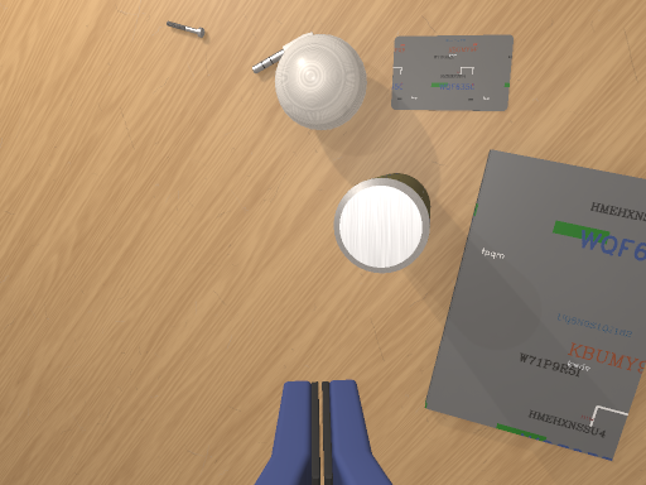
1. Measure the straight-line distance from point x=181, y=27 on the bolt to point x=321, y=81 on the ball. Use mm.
153 mm
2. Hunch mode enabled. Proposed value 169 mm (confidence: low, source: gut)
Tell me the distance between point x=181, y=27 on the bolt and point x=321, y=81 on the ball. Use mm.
153 mm
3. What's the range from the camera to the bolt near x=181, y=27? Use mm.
417 mm
